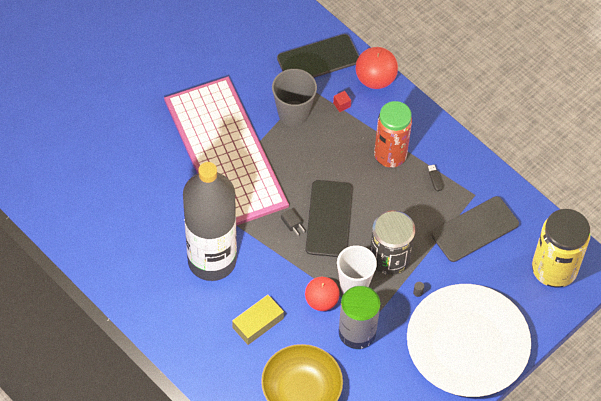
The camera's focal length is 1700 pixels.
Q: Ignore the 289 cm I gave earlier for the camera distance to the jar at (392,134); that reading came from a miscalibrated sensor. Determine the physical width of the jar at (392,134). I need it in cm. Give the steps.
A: Distance from the camera ≈ 305.7 cm
Endpoints: (376, 131), (409, 136)
Size in pixels = √((409 − 376)² + (136 − 131)²) = 33 px
Physical size = distance from the camera × size in pixels ÷ focal length = 305.7 × 33 ÷ 1700 = 5.9 cm
